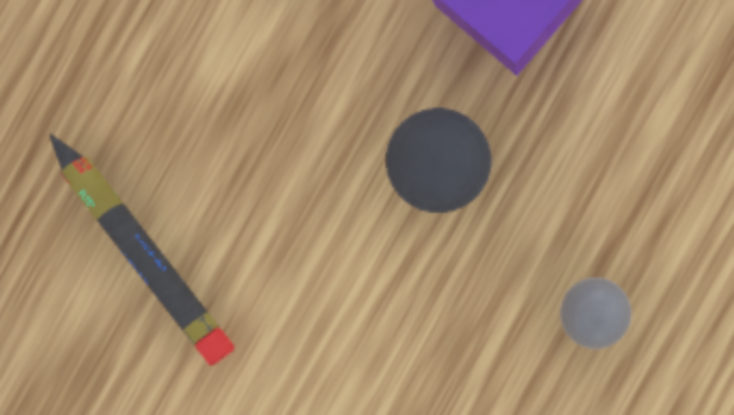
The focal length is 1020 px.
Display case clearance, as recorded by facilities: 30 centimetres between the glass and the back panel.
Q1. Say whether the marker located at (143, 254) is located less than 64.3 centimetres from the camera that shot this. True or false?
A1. true

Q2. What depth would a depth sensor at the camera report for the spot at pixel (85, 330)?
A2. approximately 46.2 centimetres

